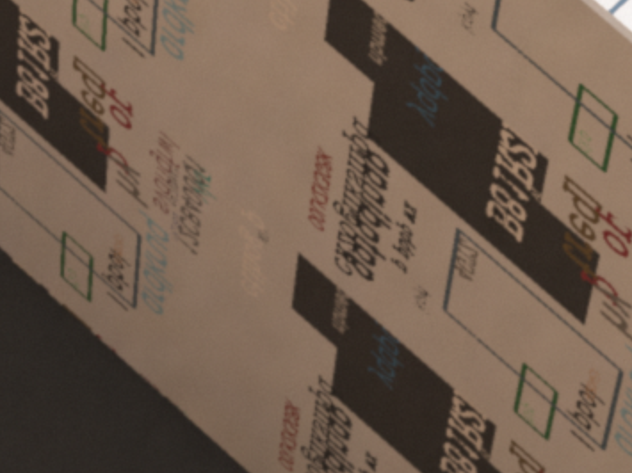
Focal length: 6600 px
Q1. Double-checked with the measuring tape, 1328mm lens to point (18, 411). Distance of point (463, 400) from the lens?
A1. 1211mm

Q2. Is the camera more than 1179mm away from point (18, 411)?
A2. yes

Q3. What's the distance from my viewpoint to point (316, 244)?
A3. 1212mm

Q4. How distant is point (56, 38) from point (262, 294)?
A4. 63mm

